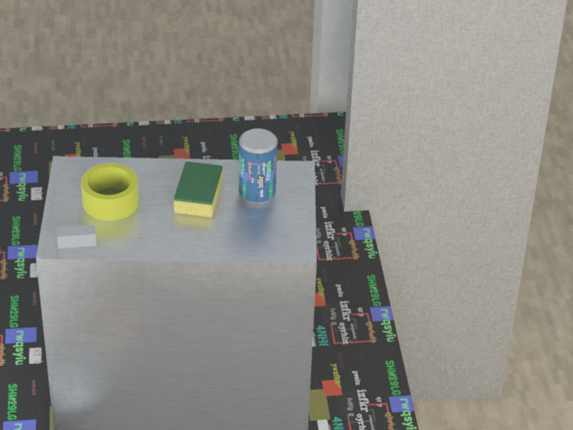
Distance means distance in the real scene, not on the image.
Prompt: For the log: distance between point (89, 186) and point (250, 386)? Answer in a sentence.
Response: Point (89, 186) and point (250, 386) are 0.47 metres apart.

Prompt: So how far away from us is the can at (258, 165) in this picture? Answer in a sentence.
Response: The can at (258, 165) is at a depth of 2.8 metres.

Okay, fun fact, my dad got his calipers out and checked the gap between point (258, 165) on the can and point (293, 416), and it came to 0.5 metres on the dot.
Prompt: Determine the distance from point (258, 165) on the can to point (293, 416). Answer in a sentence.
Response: In the real scene, point (258, 165) on the can and point (293, 416) are separated by 0.5 metres, point to point.

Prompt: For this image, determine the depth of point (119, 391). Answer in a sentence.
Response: Along the camera's viewing axis, point (119, 391) is 2.94 metres out.

